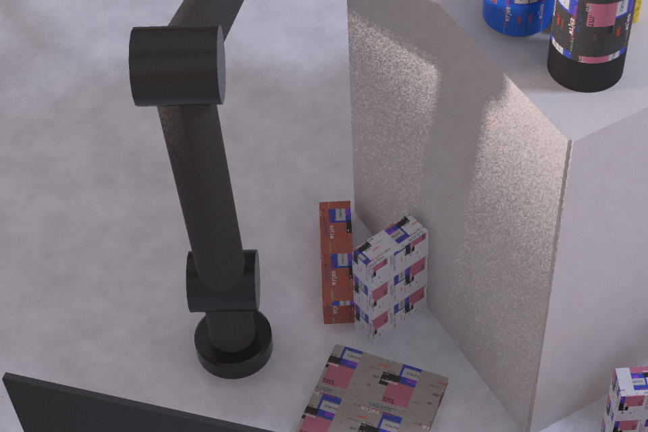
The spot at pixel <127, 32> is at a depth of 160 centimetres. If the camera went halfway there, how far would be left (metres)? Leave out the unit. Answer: 0.8
